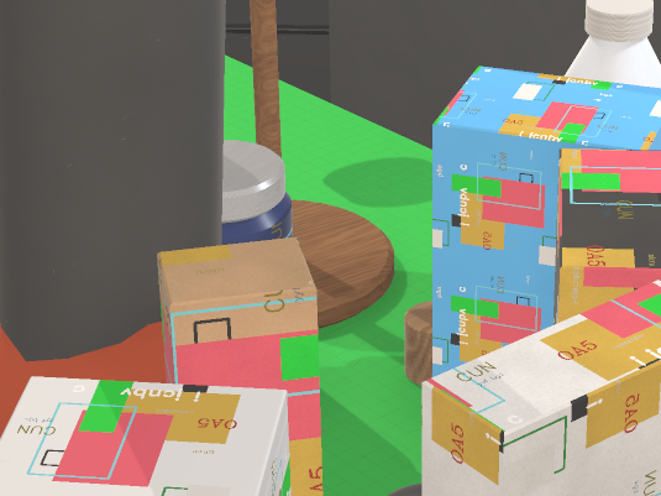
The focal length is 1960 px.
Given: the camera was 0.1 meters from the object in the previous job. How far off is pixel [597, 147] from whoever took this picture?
around 0.78 meters
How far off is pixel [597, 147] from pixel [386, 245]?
around 0.24 meters
